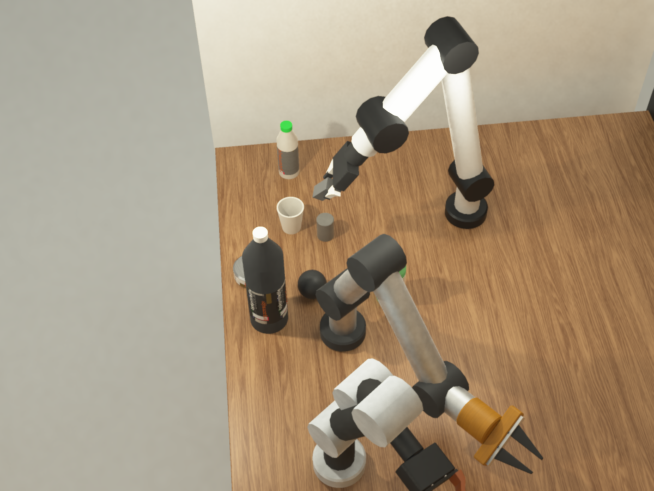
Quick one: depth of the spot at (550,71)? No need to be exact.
2.6m
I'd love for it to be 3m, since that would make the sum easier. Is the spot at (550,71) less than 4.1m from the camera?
Yes
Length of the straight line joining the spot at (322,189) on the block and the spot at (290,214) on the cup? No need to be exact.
0.3m
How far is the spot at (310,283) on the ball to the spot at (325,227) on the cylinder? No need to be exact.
0.2m
